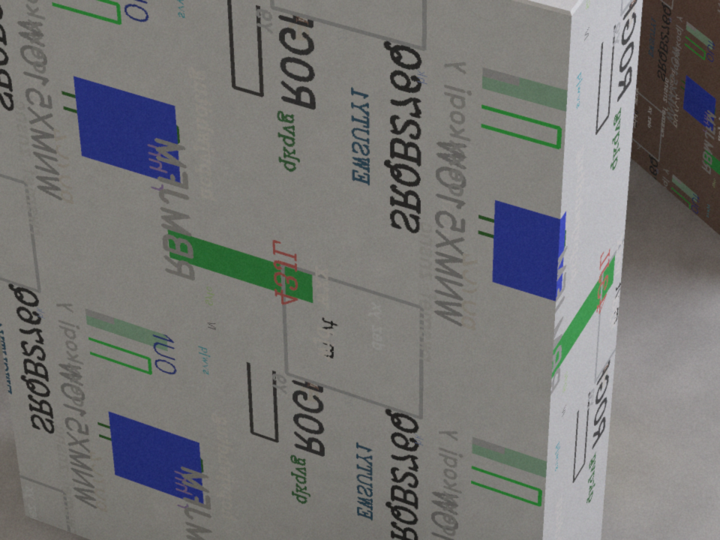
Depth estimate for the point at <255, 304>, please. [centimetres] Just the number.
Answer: 76.8
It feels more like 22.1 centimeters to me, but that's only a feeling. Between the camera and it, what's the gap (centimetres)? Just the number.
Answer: 76.8
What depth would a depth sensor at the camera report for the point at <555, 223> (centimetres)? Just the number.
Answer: 69
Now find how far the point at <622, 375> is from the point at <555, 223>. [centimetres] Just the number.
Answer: 26.9
